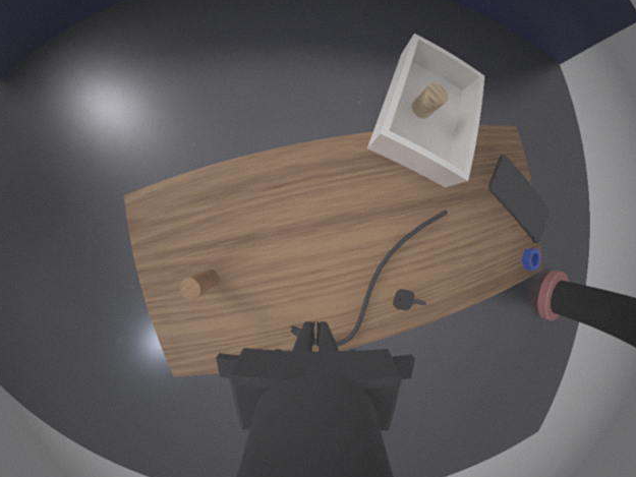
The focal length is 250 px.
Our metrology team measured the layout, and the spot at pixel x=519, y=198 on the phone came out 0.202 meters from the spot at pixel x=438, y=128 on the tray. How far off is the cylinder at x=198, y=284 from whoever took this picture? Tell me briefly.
0.251 meters from the camera.
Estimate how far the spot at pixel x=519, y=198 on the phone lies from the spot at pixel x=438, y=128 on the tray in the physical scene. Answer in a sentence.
It's 0.202 meters.
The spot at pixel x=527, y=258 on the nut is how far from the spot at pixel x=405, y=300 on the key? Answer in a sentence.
I get 0.262 meters.
